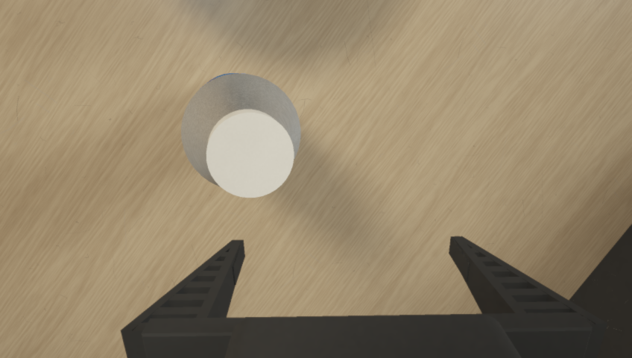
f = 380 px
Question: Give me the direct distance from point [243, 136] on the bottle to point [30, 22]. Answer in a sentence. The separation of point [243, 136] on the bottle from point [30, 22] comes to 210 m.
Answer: About 210 mm, going by the photo. Is 210 m a typo?

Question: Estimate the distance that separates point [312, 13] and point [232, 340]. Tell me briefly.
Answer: Straight line: 254 mm.

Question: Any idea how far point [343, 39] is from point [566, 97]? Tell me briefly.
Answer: Approximately 220 mm.

